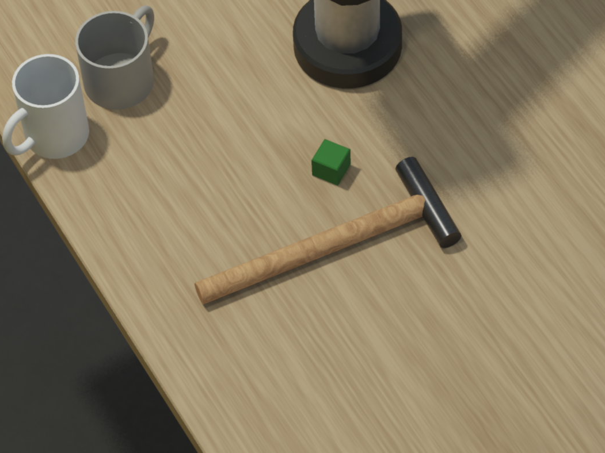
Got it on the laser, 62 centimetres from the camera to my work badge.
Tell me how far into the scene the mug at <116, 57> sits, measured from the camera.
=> 241 centimetres.
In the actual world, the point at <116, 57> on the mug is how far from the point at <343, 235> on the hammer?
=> 37 centimetres.
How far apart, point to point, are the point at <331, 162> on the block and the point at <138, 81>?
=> 24 centimetres.
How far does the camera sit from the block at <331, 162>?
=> 229 centimetres.
